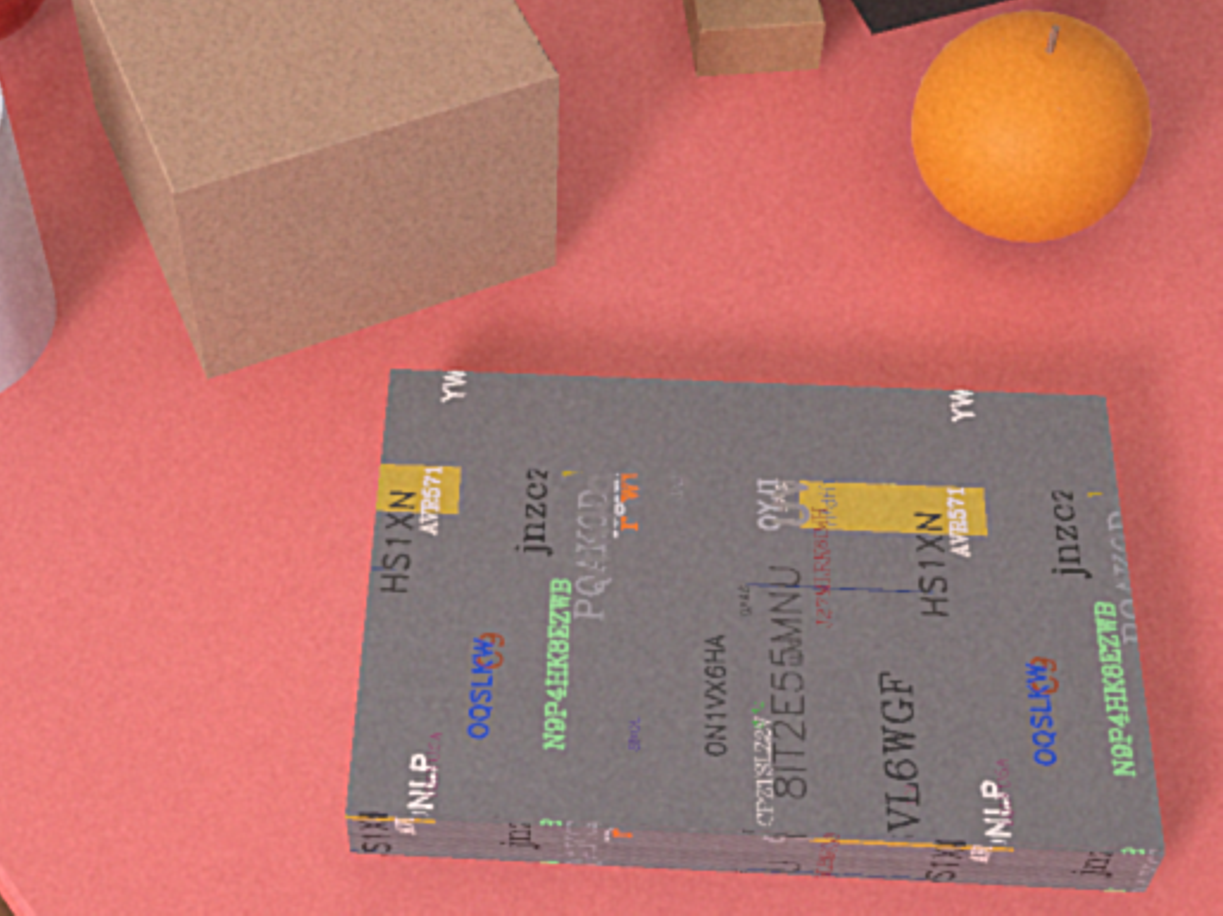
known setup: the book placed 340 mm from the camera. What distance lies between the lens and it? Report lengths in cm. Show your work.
Depth = 34.0 cm (from the question)
There's nothing to calculate: the depth is 34.0 cm.
